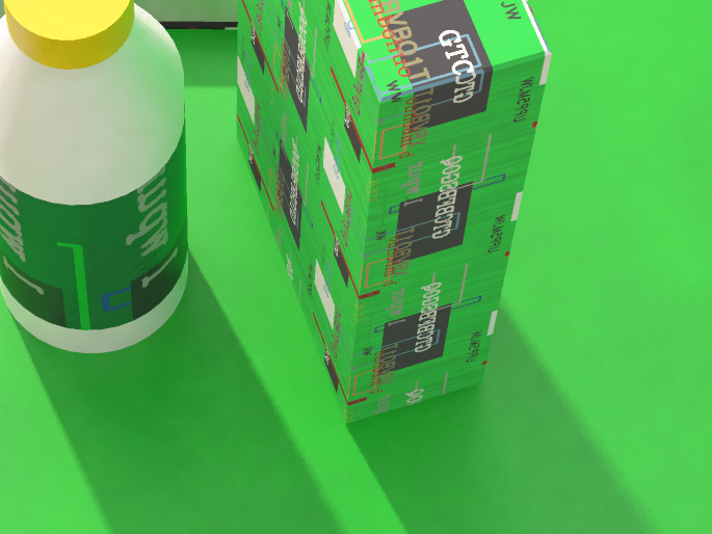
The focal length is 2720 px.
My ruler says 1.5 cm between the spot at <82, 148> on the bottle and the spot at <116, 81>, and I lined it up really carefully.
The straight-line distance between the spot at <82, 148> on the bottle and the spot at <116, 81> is 1.5 cm.
